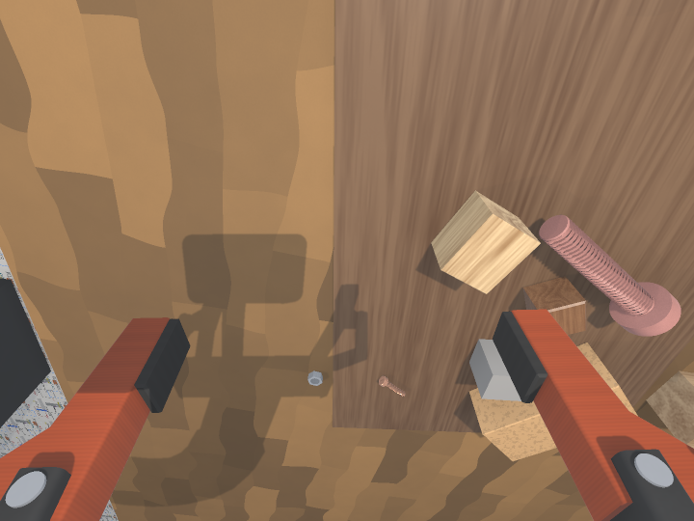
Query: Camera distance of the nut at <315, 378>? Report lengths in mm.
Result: 338 mm
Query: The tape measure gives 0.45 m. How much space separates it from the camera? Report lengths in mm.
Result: 450 mm
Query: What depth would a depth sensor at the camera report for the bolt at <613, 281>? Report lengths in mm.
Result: 301 mm
